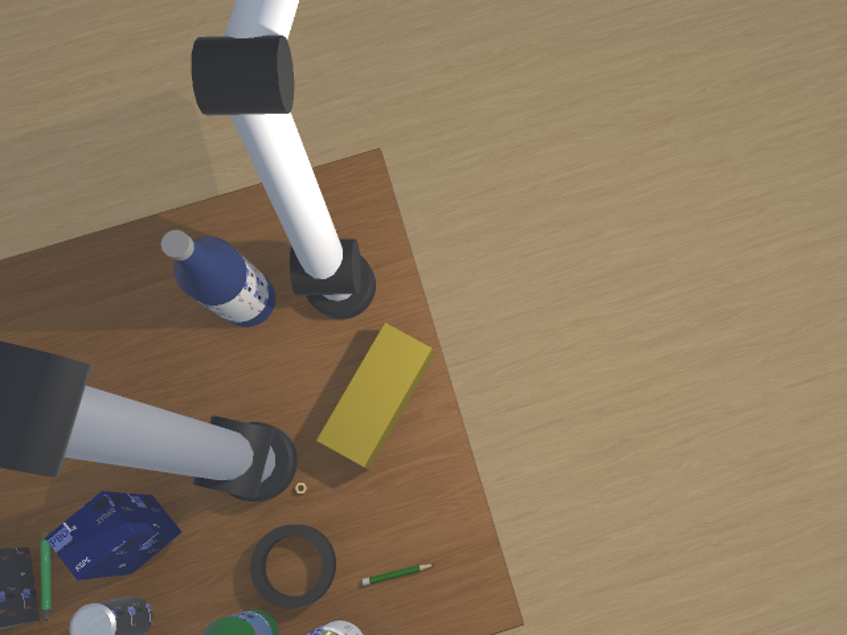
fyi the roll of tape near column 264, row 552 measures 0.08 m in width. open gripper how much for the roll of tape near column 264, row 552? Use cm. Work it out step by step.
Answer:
True size ≈ 8.0 cm, as given
Answer: 8.0 cm
